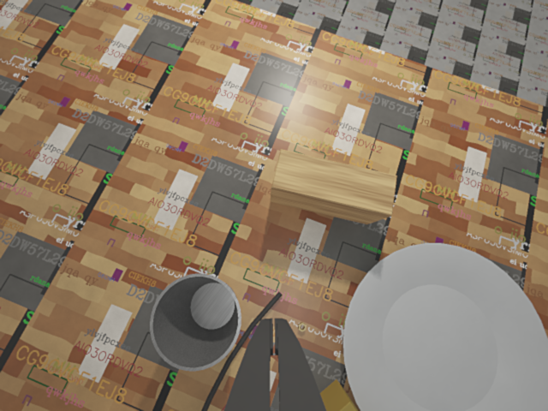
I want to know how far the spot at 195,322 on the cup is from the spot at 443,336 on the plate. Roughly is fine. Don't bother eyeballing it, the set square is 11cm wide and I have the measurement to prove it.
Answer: 33cm
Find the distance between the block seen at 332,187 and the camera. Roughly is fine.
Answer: 29cm
